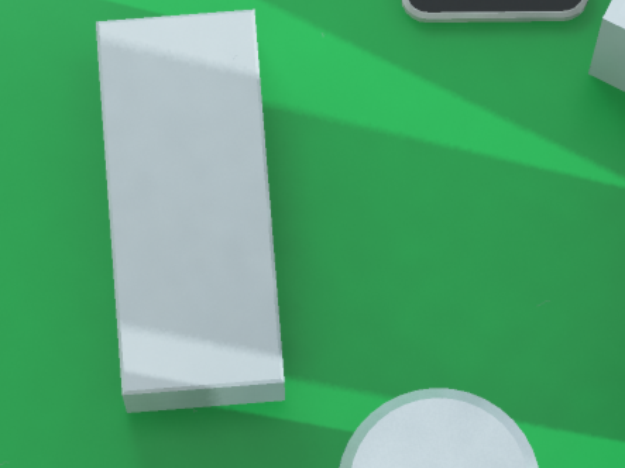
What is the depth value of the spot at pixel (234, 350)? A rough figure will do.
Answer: 1.4 metres
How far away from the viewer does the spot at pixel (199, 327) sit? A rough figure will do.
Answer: 1.4 metres
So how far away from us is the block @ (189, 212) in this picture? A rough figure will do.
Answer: 1.4 metres
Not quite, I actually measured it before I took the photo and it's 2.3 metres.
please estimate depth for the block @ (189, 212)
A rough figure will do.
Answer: 2.3 metres
